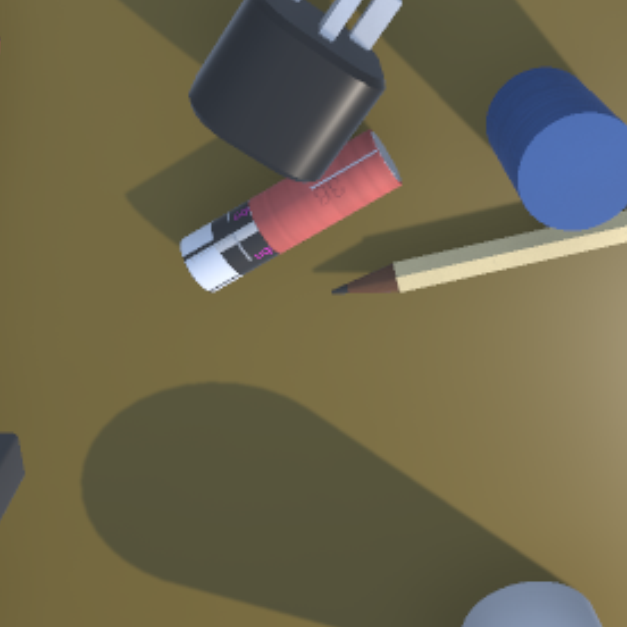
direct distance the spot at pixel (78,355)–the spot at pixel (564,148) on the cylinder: 17 centimeters
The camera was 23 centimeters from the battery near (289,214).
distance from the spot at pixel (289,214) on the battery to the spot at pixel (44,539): 16 centimeters
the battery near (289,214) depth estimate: 23 centimeters
